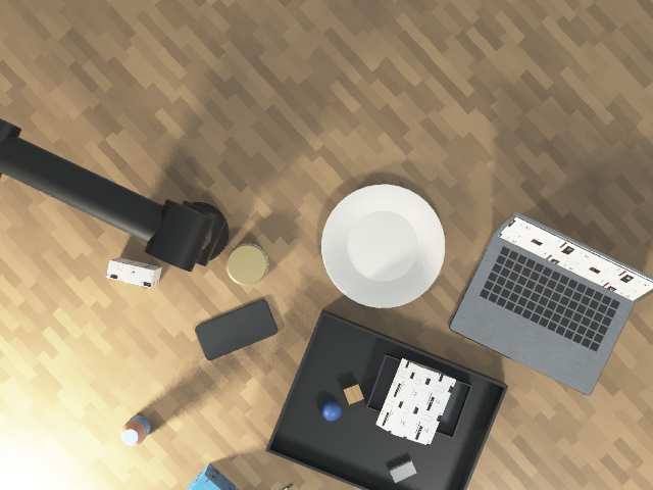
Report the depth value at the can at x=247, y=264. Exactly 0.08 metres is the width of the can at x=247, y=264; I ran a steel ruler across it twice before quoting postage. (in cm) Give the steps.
True size = 8.0 cm (from the question)
Endpoints: (232, 250), (262, 279)
Apparent size = √((262 - 232)² + (279 - 250)²) = 42 px
Focal length ≈ 1780 px
Distance = focal length · true size / apparent size = 1780 · 8.0 / 42 = 339.0 cm
